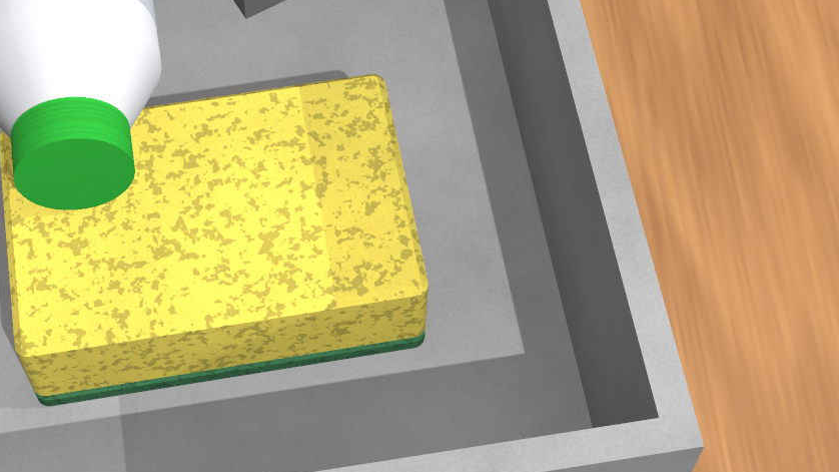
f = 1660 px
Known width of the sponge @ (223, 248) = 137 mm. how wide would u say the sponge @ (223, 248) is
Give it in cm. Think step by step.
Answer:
True size ~ 13.7 cm (as stated)
Answer: 13.7 cm
